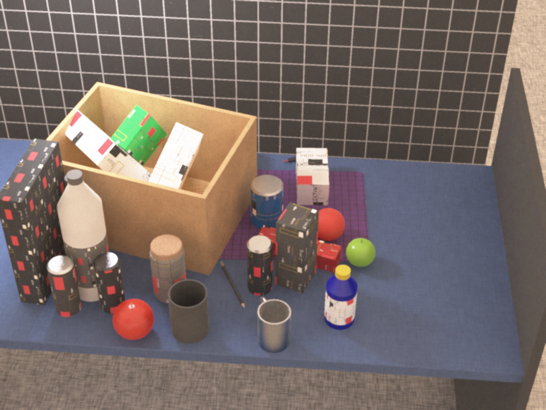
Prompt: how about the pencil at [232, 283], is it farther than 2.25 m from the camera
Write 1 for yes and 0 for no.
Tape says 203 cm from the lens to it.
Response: 0

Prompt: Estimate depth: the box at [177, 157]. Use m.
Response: Approx. 2.01 m.

